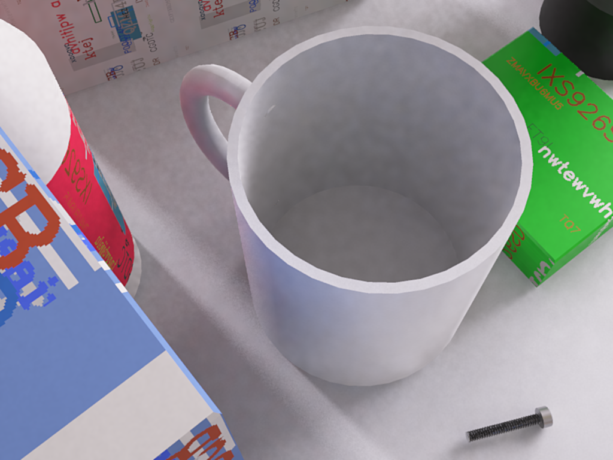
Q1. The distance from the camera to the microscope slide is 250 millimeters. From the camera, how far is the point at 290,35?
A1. around 370 millimeters

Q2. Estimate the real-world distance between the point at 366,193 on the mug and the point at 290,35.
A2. around 88 millimeters

